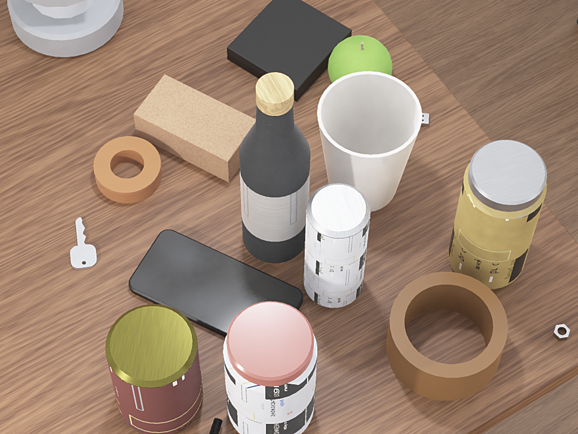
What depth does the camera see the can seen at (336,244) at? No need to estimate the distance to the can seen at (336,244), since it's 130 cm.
130 cm
